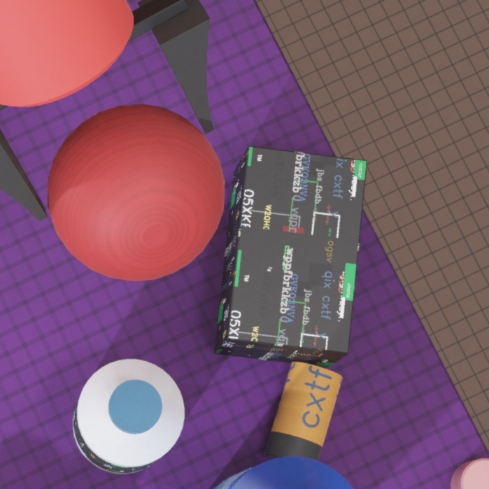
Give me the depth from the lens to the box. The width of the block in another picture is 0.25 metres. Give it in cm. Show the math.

Actual size ~ 8.5 cm
Opposite edges: (225, 249), (357, 264)
Size in pixels = sqrt((357 - 225)**2 + (264 - 249)**2) = 133 px
Focal length ~ 1880 px
Distance from the camera = focal length * actual size / size in pixels = 1880 * 8.5 / 133 = 120.2 cm
